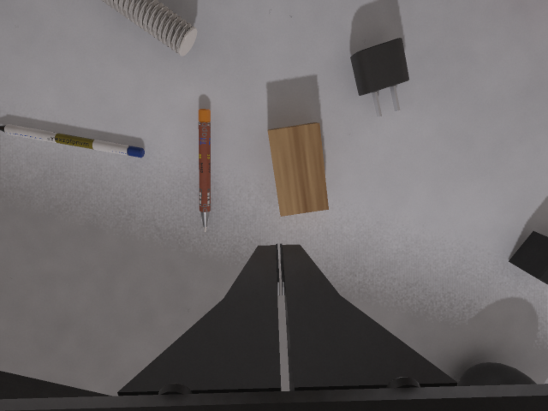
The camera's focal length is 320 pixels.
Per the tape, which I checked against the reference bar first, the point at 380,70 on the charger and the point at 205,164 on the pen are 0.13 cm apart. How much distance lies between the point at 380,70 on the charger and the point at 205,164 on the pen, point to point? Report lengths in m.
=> 0.13 cm can't be right. It looks like about 0.134 m.
